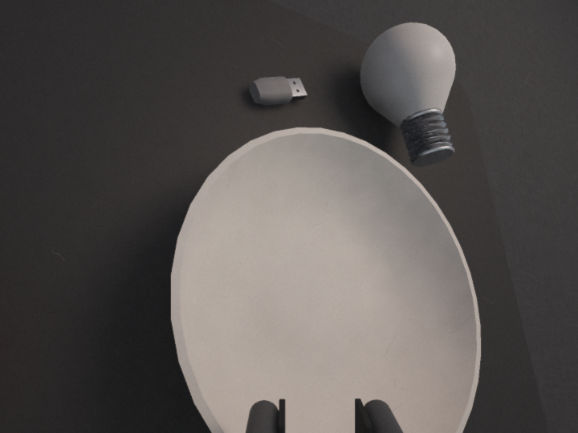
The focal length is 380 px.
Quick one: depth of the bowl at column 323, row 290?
The camera is 7.3in from the bowl at column 323, row 290.
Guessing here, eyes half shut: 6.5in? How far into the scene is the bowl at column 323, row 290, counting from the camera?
Looks like 7.3in.
